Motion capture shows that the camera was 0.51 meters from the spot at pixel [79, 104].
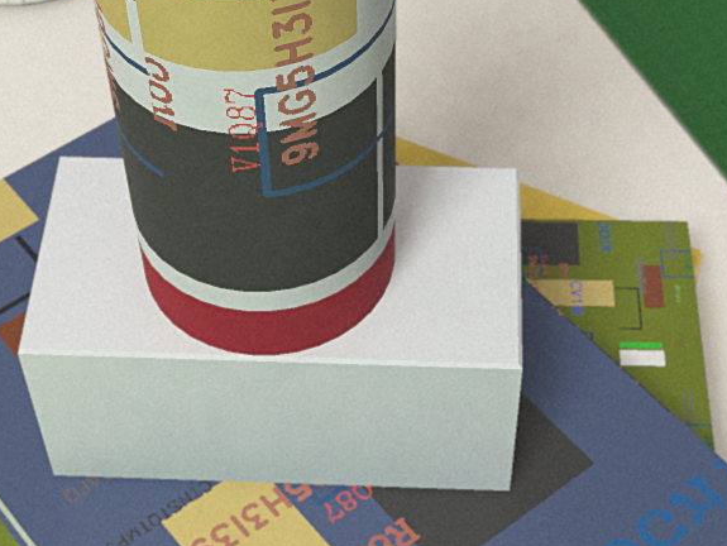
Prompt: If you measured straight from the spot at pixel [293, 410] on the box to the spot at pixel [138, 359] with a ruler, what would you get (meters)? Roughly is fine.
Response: 0.03 meters.

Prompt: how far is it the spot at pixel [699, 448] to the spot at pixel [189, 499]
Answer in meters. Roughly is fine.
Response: 0.12 meters.

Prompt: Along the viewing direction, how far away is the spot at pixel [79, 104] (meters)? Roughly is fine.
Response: 0.51 meters.

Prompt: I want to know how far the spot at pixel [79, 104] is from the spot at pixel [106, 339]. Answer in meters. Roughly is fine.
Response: 0.18 meters.

